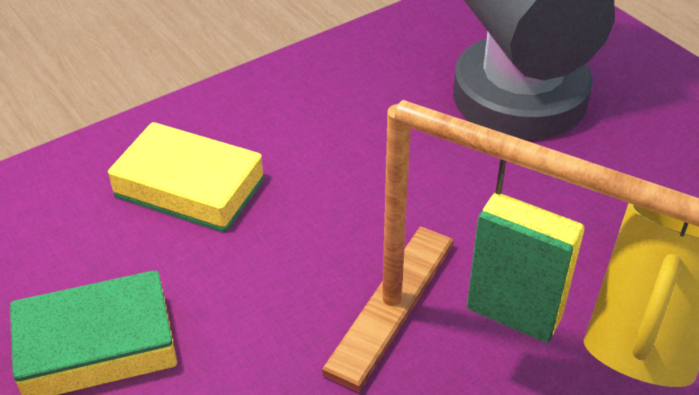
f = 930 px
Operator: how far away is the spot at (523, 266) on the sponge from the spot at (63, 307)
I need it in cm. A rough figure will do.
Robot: 33 cm
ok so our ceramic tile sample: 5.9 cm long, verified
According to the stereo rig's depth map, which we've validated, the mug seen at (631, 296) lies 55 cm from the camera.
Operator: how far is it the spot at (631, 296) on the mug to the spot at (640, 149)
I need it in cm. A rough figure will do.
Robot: 32 cm
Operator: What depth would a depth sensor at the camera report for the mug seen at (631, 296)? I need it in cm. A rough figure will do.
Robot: 55 cm
